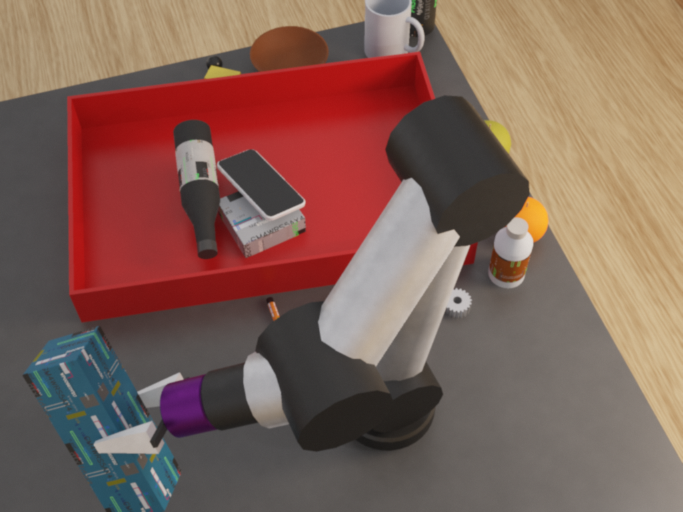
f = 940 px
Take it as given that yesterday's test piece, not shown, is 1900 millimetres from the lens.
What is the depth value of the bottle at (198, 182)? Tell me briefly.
The z-distance from the camera to the bottle at (198, 182) is 1442 millimetres.
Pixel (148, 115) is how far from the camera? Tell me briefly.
Pixel (148, 115) sits 1626 millimetres from the camera.
